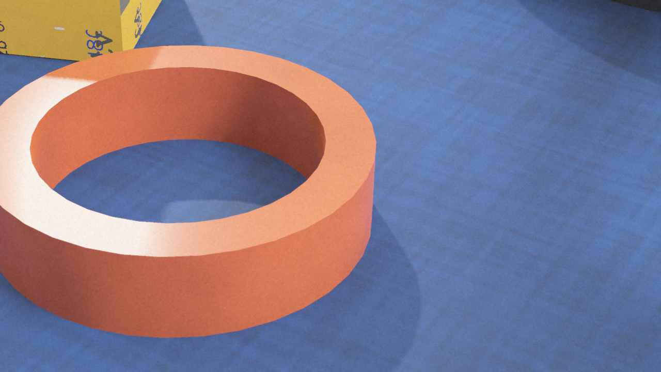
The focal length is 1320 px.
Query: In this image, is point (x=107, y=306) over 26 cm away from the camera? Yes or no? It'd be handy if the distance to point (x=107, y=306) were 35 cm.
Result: yes
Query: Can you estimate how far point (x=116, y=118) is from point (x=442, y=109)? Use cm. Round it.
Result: 10
